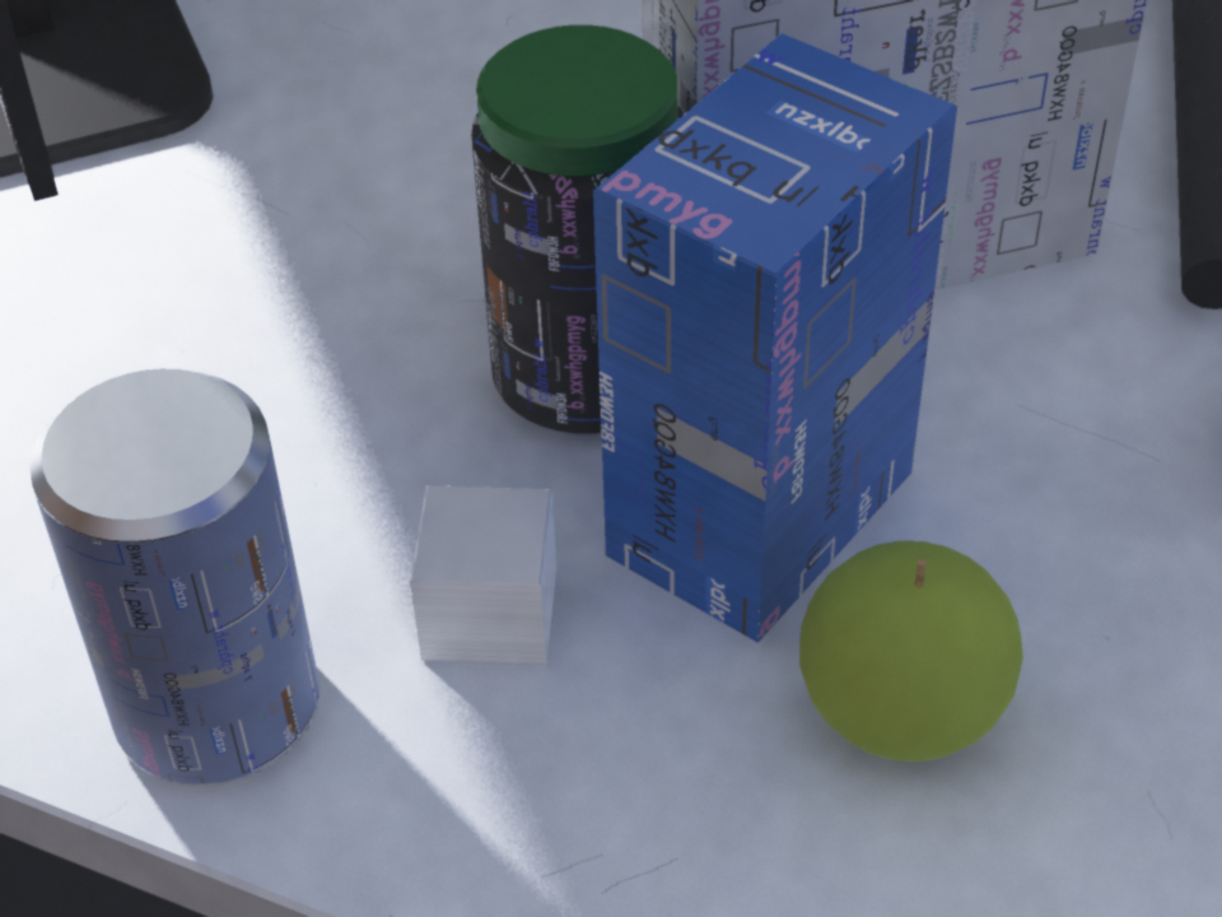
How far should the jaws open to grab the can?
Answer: Something like 0.063 metres.
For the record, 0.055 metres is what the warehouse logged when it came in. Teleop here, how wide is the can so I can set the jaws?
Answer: 0.055 metres
